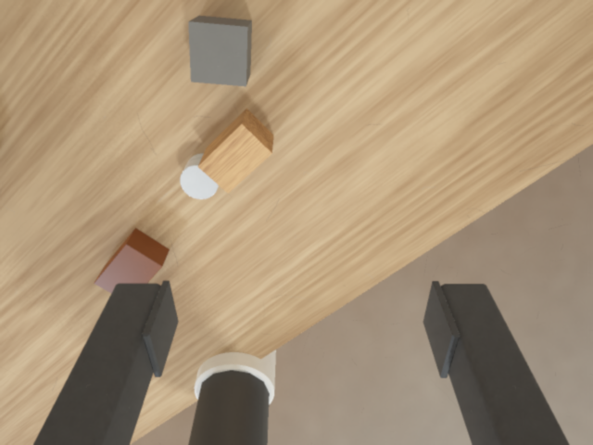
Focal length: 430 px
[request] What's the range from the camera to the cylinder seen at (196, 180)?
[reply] The depth of the cylinder seen at (196, 180) is 34.5 cm.
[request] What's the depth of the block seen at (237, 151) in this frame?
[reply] The block seen at (237, 151) is at a depth of 31.7 cm.
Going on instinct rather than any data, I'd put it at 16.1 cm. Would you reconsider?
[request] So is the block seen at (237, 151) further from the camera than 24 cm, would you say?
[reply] Yes
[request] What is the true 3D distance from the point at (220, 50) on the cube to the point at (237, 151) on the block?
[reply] The direct distance between the point at (220, 50) on the cube and the point at (237, 151) on the block works out to 7 cm.
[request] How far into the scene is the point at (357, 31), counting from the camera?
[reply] The point at (357, 31) has a depth from the camera of 31.3 cm.
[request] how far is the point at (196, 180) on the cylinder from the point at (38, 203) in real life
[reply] Going straight from the point at (196, 180) on the cylinder to the point at (38, 203) covers 15.3 cm.
